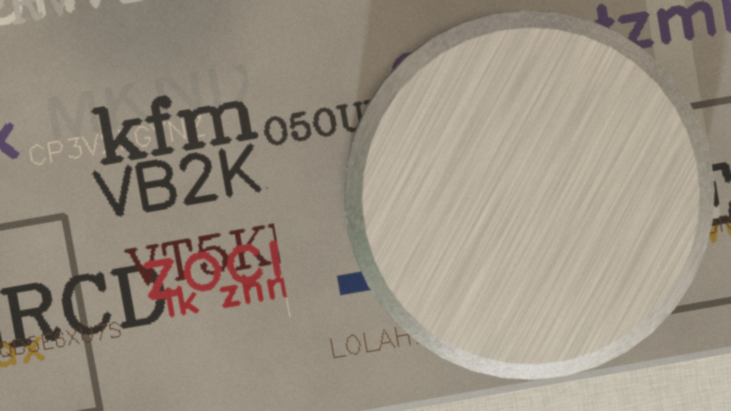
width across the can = 84 mm
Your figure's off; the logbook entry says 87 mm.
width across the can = 87 mm
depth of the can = 527 mm
